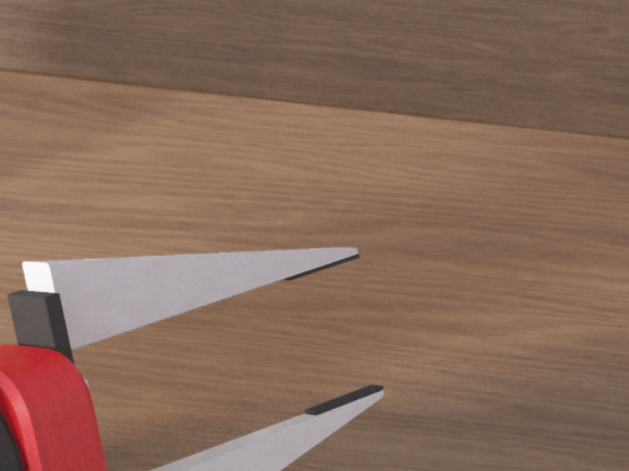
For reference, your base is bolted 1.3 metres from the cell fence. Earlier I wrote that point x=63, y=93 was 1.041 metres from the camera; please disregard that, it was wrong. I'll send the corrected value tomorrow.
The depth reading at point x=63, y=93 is 1.093 metres.
